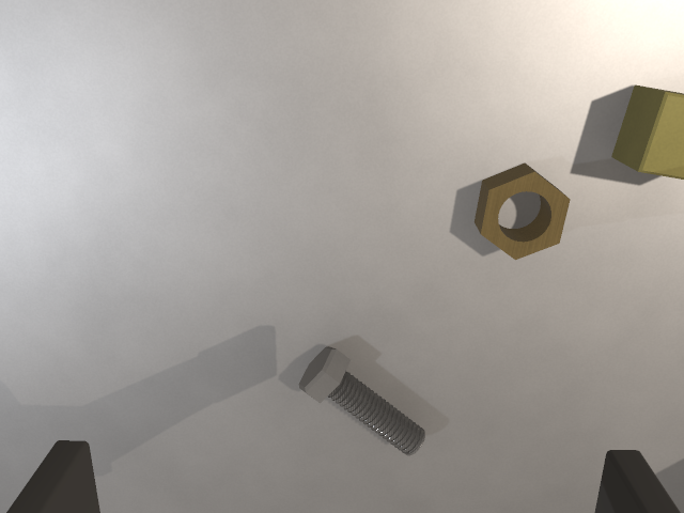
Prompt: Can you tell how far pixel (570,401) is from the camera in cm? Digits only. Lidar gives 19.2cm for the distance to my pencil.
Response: 23.7

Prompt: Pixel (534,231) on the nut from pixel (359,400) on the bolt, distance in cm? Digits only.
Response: 8.5

